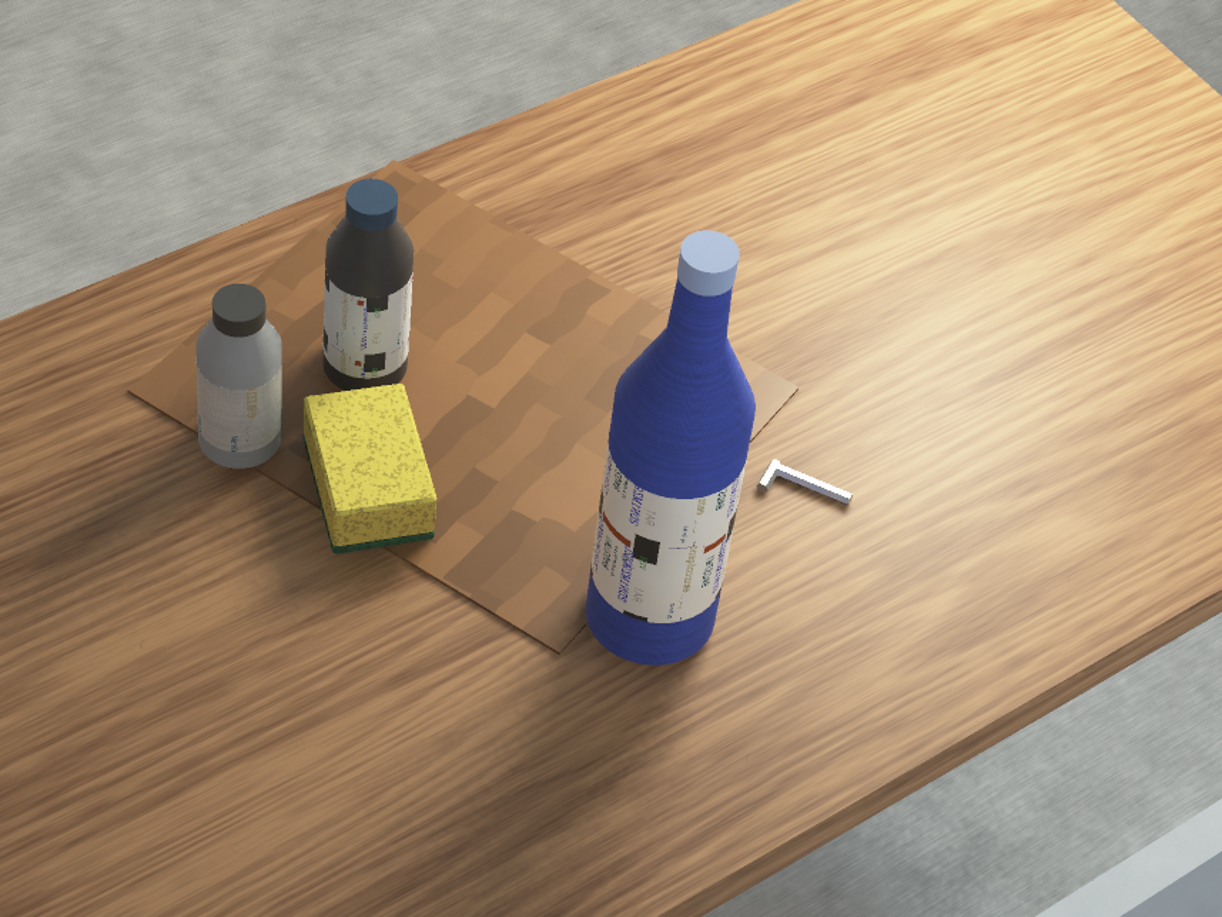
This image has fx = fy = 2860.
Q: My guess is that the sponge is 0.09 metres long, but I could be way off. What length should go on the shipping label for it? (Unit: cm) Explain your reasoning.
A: Depth ≈ 167.8 cm
Endpoints: (350, 391), (389, 544)
Size in pixels = √((389 - 350)² + (544 - 391)²) = 158 px
True size = depth · size in pixels / focal length = 167.8 · 158 / 2860 = 9.3 cm
